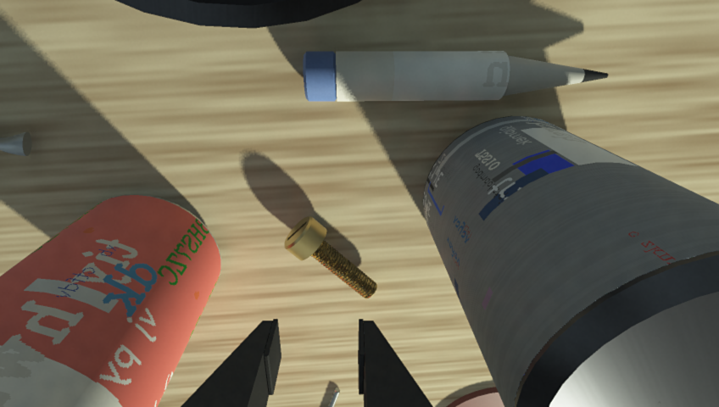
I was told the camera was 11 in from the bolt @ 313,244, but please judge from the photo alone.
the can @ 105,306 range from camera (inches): 4
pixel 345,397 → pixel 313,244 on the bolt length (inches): 5
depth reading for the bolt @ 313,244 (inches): 6
